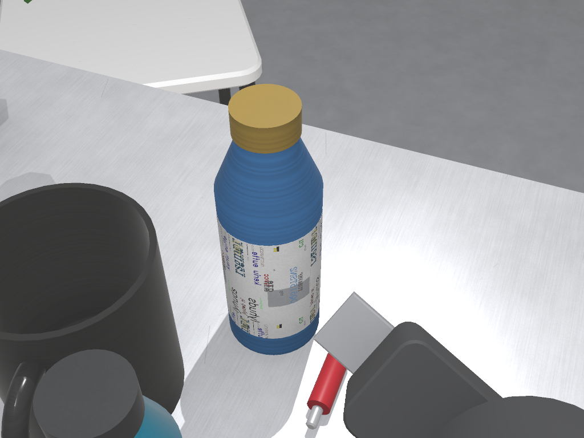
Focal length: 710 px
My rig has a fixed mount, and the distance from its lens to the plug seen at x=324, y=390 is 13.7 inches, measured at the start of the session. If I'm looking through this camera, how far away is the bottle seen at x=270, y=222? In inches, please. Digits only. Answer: 12
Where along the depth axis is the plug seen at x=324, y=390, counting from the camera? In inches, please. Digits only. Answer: 13.7
